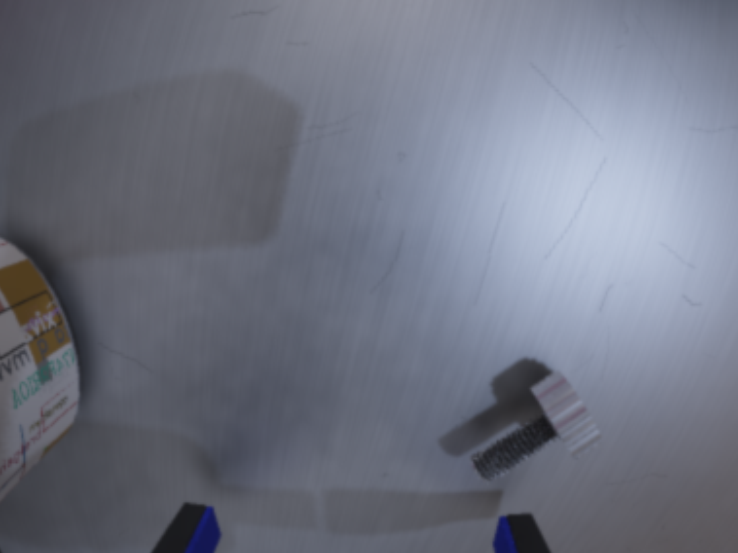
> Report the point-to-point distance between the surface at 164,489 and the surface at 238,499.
2.4cm
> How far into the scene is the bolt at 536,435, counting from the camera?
8.1cm
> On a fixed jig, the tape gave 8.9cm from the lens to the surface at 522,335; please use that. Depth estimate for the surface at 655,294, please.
8.5cm
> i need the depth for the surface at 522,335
8.9cm
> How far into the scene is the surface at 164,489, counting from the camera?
10.3cm
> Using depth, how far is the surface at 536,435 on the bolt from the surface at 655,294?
4.5cm
